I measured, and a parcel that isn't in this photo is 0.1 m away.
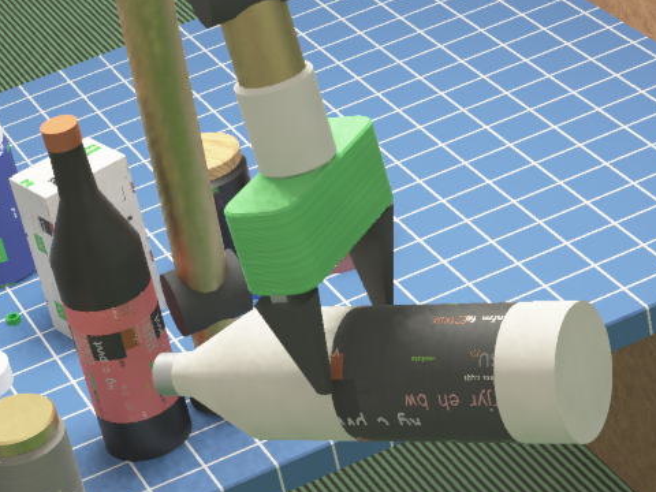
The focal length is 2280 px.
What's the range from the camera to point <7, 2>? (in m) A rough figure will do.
About 4.7 m from the camera.
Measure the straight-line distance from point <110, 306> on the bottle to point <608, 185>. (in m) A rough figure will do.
Roughly 0.5 m in a straight line.
